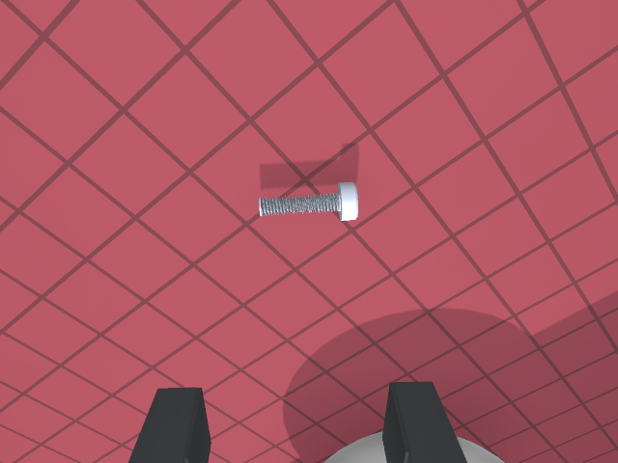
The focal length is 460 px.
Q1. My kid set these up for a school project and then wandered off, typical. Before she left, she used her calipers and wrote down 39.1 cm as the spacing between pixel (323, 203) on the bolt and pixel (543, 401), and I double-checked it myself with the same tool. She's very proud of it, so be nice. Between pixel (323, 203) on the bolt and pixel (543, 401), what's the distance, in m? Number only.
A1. 0.391

